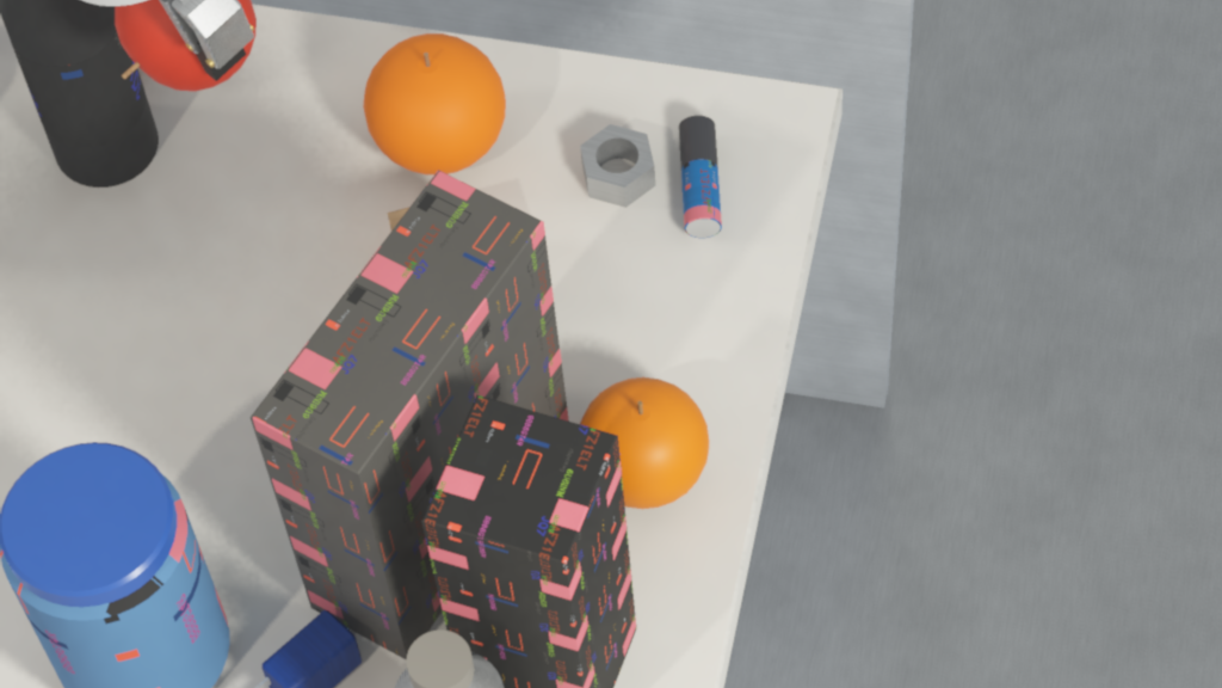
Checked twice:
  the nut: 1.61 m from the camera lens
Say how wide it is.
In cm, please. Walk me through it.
Depth ~ 161.0 cm (from the question)
Edge pixels: (583, 173), (652, 158)
Size in the image = sqrt((652 - 583)**2 + (173 - 158)**2) = 71 px
Focal length ~ 2870 px
Physical size = depth * size in the image / focal length = 161.0 * 71 / 2870 = 4.0 cm
